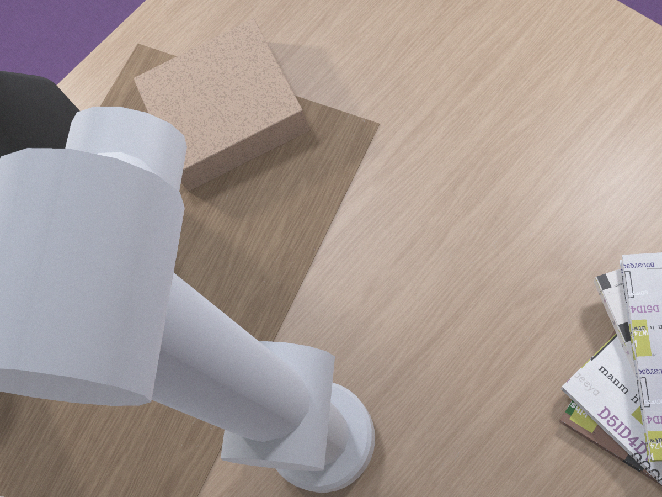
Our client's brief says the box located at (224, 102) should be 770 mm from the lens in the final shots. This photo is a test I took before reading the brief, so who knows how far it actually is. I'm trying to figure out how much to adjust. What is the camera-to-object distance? It's 905 mm away.
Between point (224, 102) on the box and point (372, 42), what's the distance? It comes to 199 mm.
